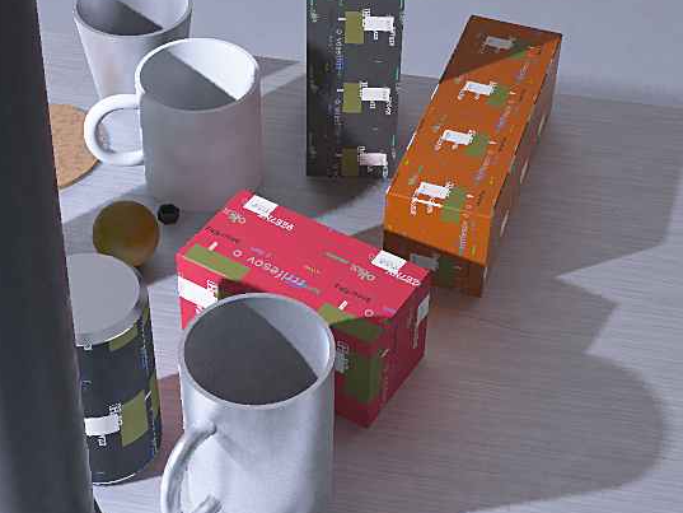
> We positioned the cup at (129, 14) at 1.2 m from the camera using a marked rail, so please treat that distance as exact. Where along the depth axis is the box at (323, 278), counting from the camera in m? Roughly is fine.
0.95 m.
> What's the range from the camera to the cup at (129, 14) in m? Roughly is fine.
1.2 m.
